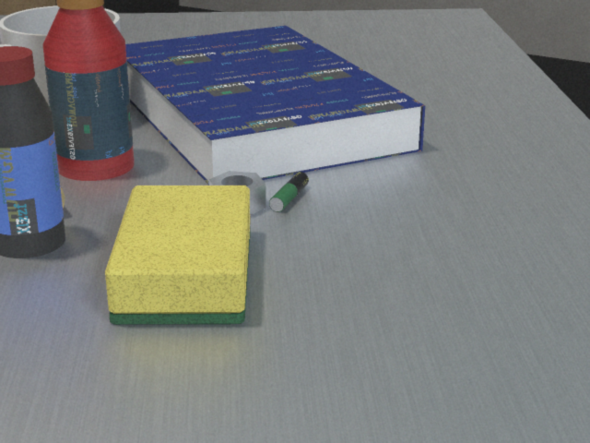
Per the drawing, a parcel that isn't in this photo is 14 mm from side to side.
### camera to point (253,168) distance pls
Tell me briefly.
I'd estimate 667 mm.

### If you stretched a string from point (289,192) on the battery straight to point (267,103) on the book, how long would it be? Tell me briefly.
~99 mm

